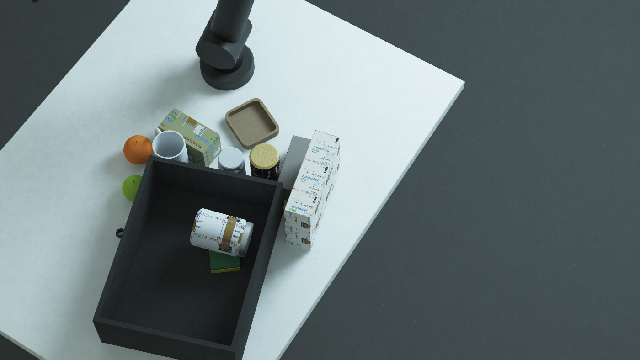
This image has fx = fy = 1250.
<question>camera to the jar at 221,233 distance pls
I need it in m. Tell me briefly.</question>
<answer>Close to 2.66 m.</answer>
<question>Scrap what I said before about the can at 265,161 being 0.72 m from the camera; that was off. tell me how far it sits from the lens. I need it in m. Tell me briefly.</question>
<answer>I'd say 2.73 m.</answer>
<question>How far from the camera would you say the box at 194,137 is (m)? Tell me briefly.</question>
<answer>2.82 m or so.</answer>
